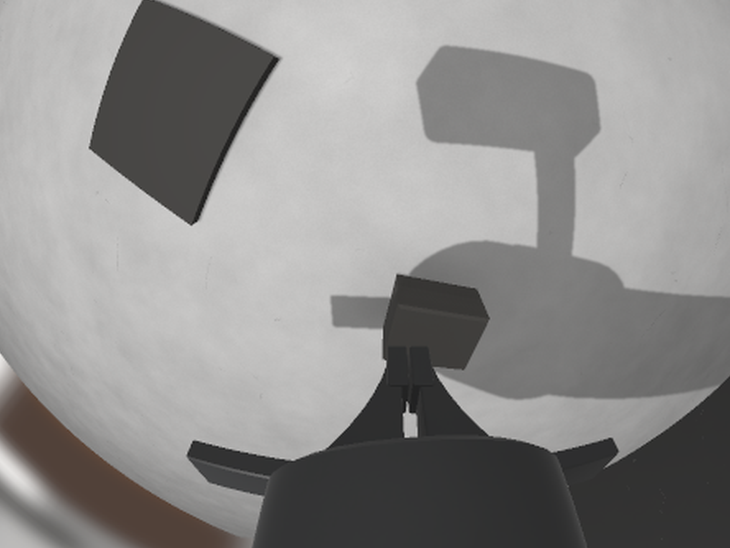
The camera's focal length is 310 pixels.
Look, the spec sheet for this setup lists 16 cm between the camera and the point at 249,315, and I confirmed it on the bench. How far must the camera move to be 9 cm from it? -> 7 cm
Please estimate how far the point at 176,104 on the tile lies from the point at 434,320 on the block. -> 14.3 cm
